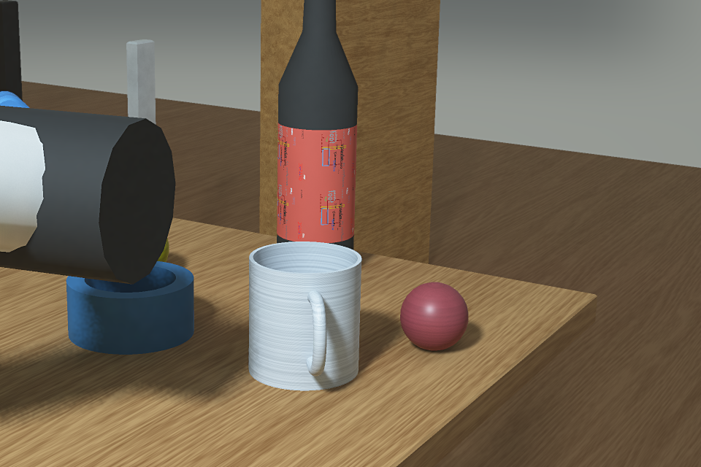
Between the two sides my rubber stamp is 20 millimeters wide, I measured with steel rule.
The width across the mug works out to 85 millimeters.
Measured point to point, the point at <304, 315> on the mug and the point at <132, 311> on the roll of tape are 157 millimeters apart.
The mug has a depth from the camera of 931 millimeters.
